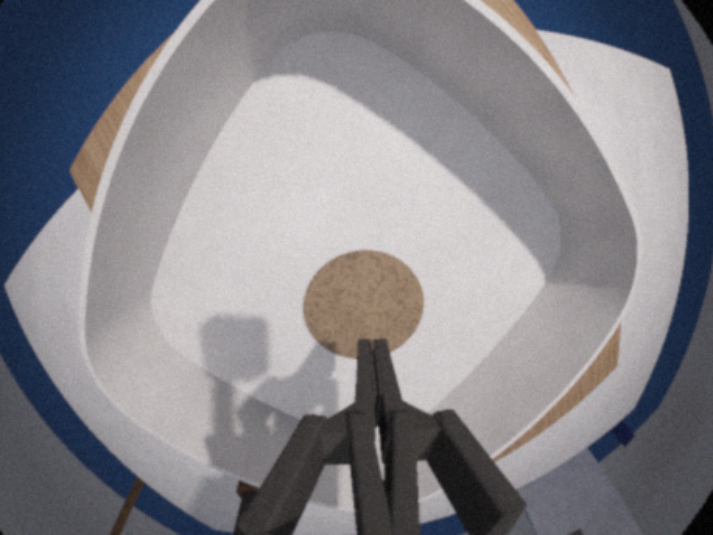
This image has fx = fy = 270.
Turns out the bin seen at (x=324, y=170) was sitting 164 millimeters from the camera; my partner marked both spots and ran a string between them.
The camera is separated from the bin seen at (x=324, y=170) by 164 millimeters.
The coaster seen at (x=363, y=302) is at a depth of 191 millimeters.
